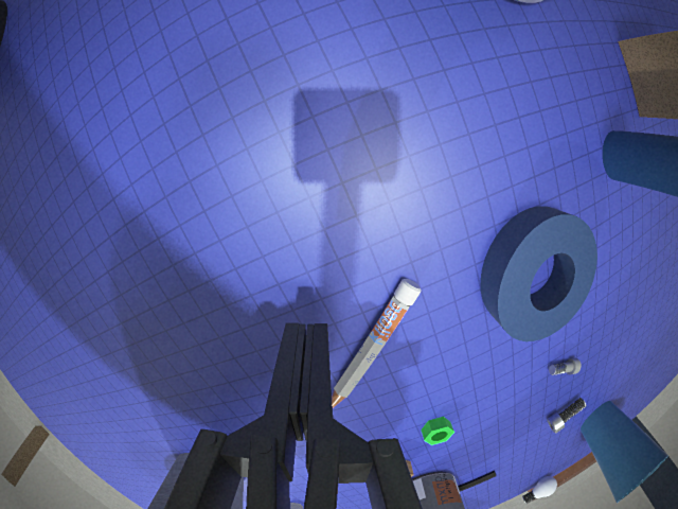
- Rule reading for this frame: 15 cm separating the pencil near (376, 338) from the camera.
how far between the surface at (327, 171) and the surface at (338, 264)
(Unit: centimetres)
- The surface at (327, 171) and the surface at (338, 264) are 5 cm apart.
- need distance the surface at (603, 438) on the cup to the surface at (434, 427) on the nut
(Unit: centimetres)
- The segment joining the surface at (603, 438) on the cup and the surface at (434, 427) on the nut has a length of 25 cm.
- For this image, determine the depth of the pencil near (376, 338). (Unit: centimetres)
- Seen from the camera, the pencil near (376, 338) lies at a depth of 15 cm.
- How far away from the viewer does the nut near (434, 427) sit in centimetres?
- Seen from the camera, the nut near (434, 427) lies at a depth of 18 cm.
